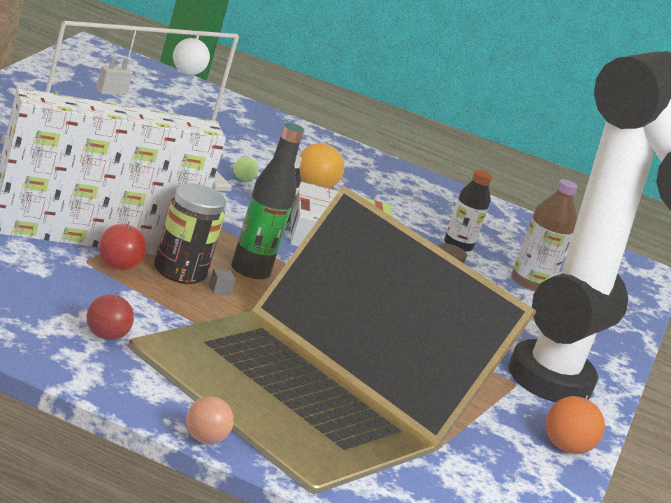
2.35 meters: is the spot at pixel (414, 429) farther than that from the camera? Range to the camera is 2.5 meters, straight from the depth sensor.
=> Yes
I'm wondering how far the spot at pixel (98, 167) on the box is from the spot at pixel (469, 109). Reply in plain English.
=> It comes to 3.48 meters.
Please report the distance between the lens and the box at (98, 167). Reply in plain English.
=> The camera is 2.69 meters from the box at (98, 167).
